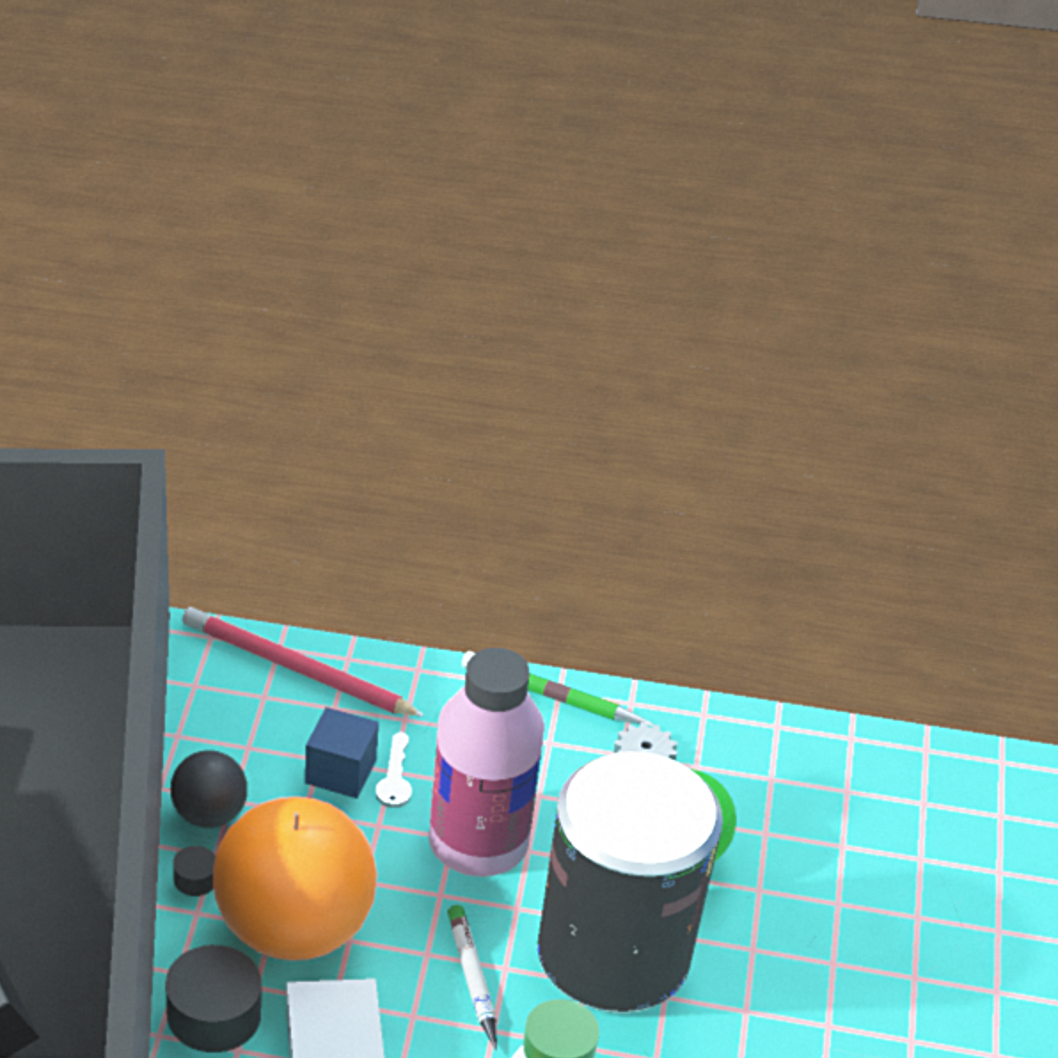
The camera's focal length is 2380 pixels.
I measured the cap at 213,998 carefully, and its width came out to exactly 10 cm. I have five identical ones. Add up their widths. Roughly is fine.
50 cm
